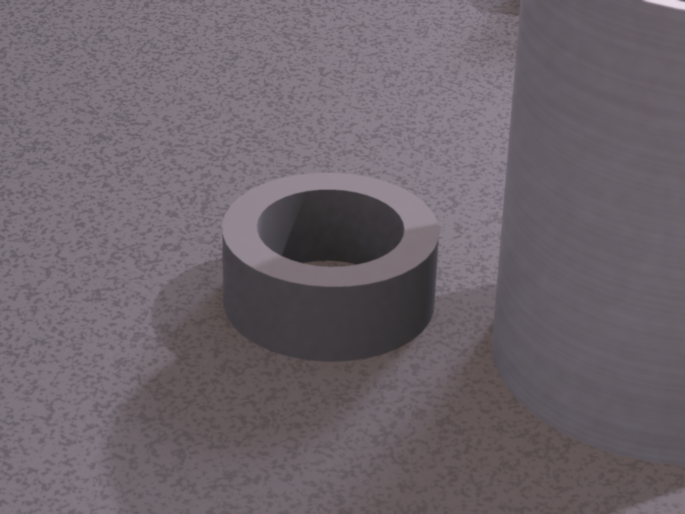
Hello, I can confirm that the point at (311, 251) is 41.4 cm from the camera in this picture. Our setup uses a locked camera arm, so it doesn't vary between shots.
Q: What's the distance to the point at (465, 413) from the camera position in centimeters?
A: 37
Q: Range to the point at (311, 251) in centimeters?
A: 41.4
